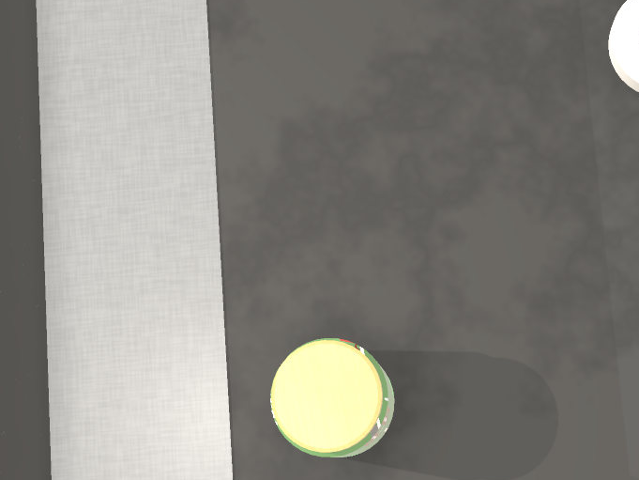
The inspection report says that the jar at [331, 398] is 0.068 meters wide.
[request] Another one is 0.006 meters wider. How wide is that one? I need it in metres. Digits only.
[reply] 0.074
